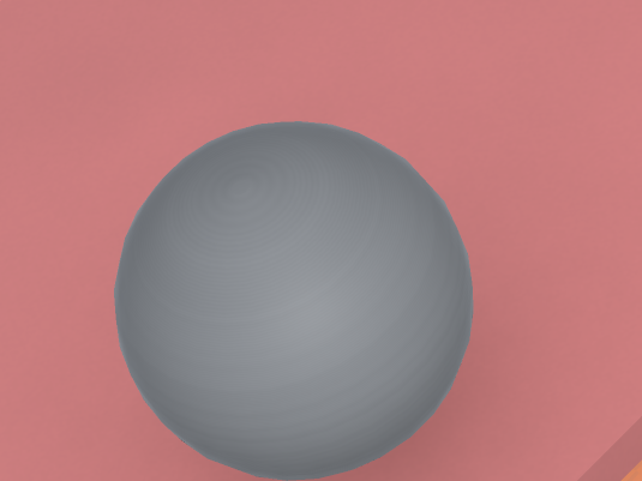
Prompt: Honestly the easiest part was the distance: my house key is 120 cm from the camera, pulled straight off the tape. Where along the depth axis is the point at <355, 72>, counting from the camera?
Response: 63 cm

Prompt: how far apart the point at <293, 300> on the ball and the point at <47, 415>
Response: 6 cm

